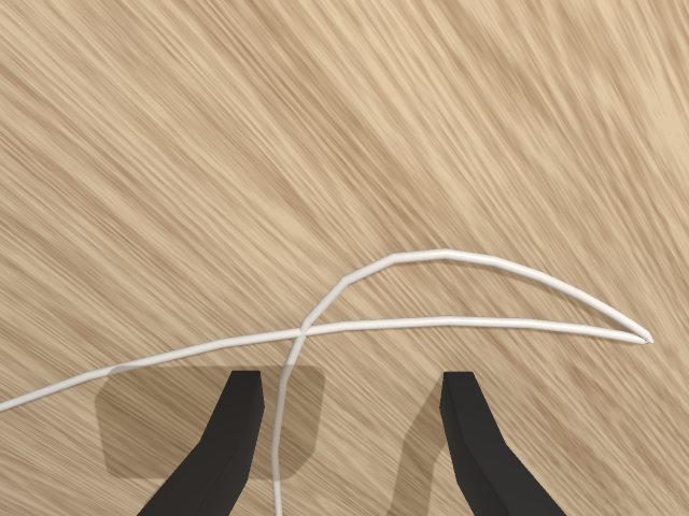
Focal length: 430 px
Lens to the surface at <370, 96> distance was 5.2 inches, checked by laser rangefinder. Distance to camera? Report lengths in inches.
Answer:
5.2 inches.
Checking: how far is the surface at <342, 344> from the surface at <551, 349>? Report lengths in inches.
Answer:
3.4 inches.
